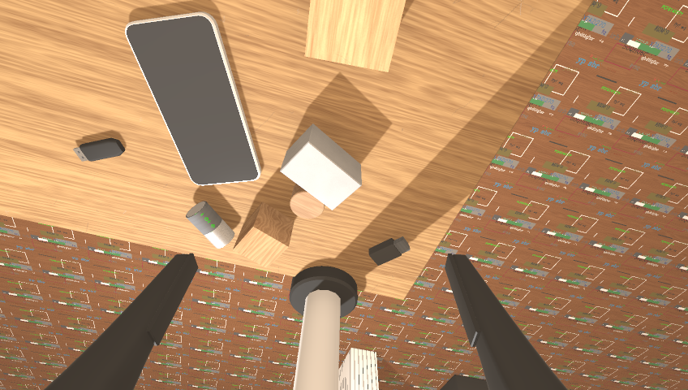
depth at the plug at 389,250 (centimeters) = 38
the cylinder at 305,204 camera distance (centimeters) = 33
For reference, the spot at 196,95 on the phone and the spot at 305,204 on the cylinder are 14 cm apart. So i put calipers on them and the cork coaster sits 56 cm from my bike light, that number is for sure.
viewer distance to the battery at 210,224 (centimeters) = 35
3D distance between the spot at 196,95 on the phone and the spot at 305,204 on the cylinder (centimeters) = 14
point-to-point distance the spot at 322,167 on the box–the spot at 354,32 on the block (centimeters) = 12
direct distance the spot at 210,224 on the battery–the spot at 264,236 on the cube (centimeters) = 7
